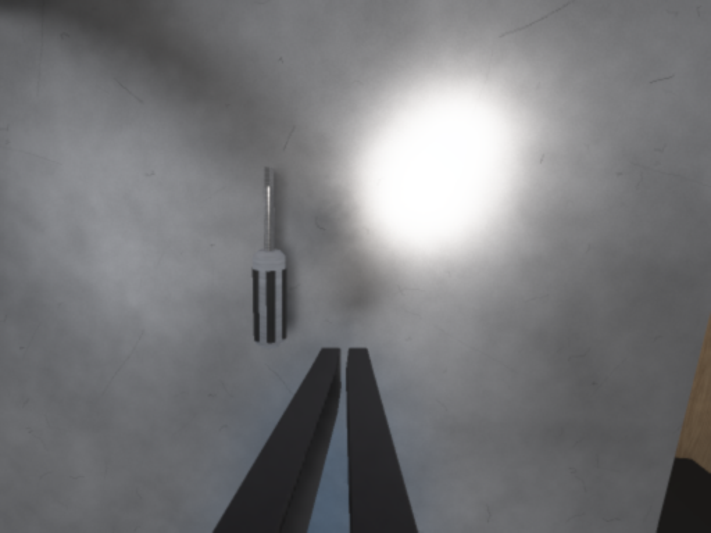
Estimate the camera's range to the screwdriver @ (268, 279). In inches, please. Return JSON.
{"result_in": 6.7}
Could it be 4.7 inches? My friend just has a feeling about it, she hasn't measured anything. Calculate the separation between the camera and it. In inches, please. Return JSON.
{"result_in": 6.7}
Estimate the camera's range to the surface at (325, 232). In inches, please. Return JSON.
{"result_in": 7.2}
